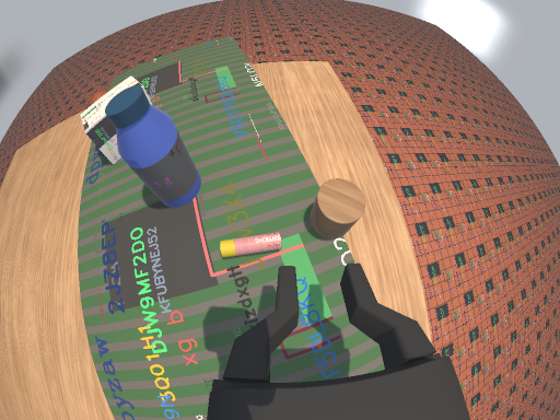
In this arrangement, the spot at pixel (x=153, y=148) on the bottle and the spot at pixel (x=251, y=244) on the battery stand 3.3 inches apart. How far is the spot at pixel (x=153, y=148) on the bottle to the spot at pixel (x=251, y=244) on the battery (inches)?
3.3 inches
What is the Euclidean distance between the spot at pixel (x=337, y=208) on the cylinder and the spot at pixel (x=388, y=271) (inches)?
About 2.6 inches
